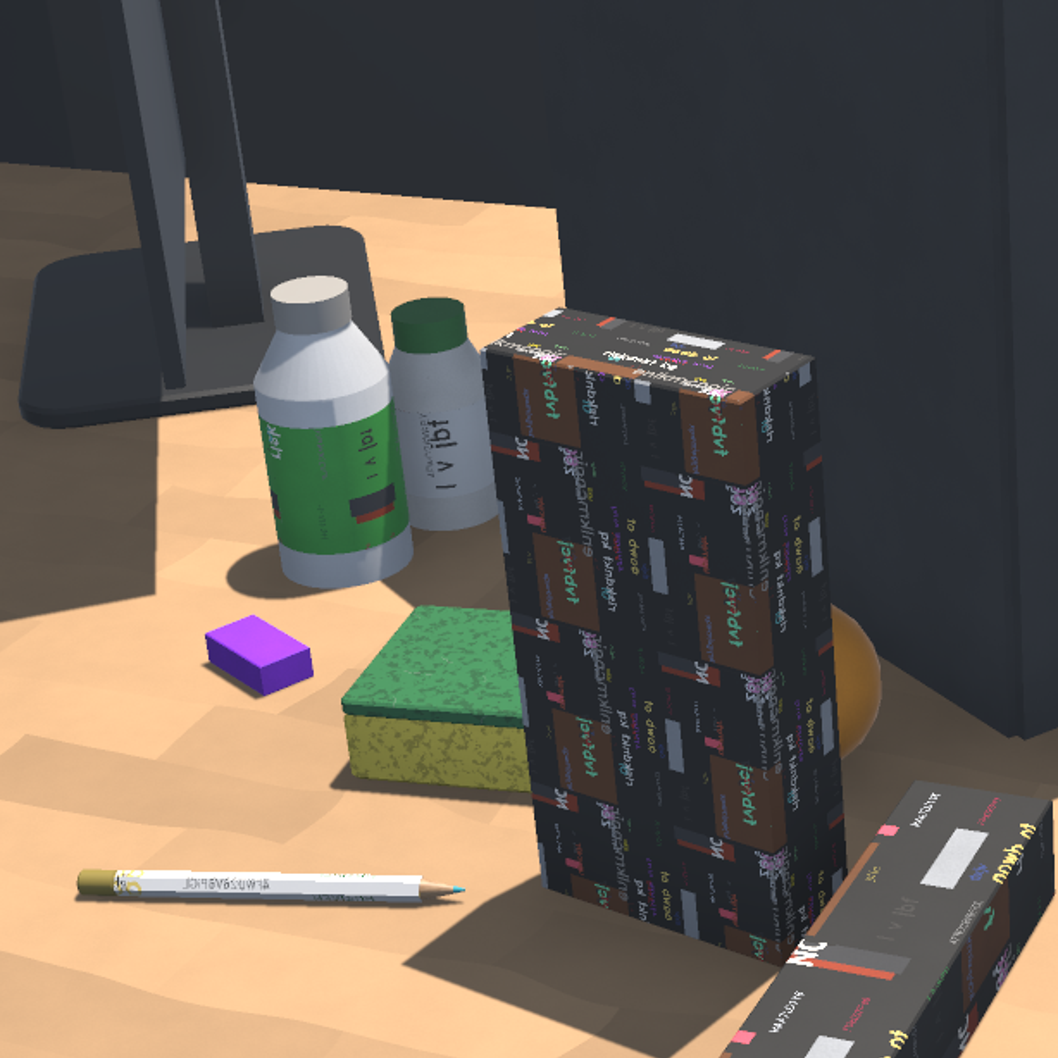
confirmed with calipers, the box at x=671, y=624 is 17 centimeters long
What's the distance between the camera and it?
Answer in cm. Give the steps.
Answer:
True size ≈ 17.0 cm (your figure)
Edges: (645, 324), (683, 933)
Apparent size = √((683 - 645)² + (933 - 324)²) = 610 px
Focal length ≈ 2900 px
Depth = focal length × true size / apparent size = 2900 × 17.0 / 610 = 80.8 cm
